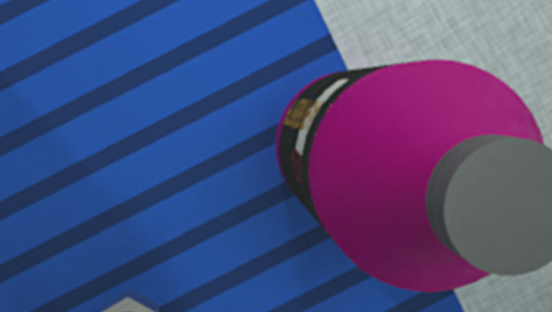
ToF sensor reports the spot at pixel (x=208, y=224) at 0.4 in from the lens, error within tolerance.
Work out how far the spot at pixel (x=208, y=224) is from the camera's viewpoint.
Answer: I think there's been a mix-up: it looks like 13 in, not 0.4 in.
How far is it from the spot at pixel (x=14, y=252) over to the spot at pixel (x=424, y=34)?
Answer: Estimated: 8.4 in.
